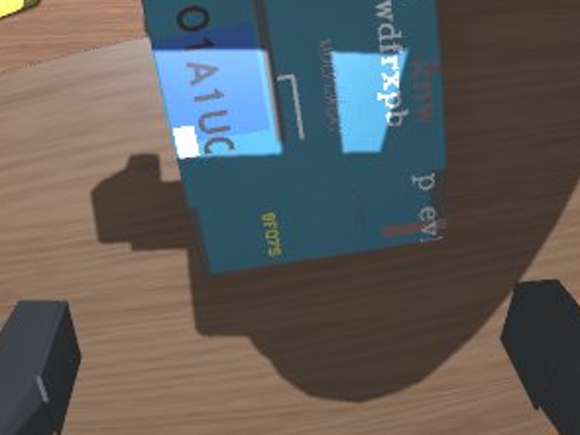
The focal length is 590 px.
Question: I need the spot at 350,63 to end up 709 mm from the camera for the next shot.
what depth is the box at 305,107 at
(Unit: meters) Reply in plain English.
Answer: Estimated at 0.191 metres.

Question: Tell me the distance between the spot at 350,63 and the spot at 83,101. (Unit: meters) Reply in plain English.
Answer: Roughly 0.112 metres in a straight line.

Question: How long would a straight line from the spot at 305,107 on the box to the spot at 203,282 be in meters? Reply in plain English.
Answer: About 0.112 metres.

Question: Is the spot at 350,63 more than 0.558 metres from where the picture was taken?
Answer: Nope

